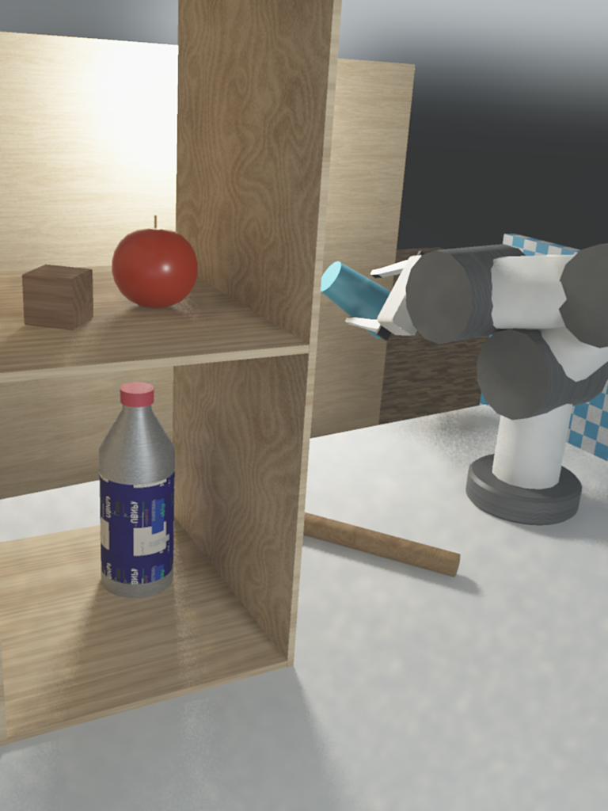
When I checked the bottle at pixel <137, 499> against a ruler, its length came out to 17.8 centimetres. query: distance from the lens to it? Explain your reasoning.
Actual span: about 17.8 cm (from the question)
Opposite edges: (136, 382), (136, 597)
Span in pixels = 597 - 382 = 215 px
Focal length: about 890 px
Distance = focal length * actual span / span in pixels = 890 * 17.8 / 215 = 73.7 cm
